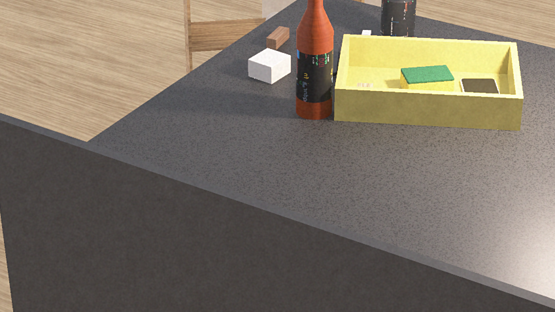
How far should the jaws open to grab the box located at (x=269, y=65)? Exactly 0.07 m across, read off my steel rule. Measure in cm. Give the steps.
Physical size = 7.0 cm (given)
No estimate is needed, so the answer is 7.0 cm.
